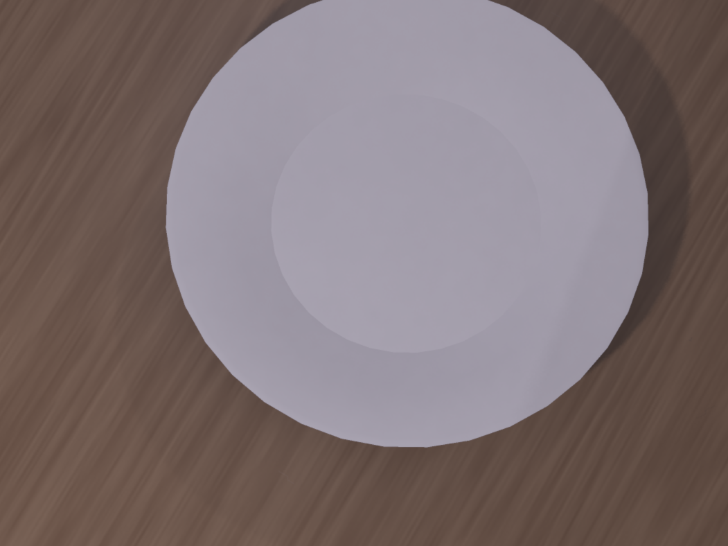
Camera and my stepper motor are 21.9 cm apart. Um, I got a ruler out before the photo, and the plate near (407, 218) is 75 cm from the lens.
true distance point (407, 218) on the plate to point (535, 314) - 4.8 cm
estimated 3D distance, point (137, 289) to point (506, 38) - 13.3 cm
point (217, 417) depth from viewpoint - 73.6 cm
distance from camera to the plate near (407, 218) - 75 cm
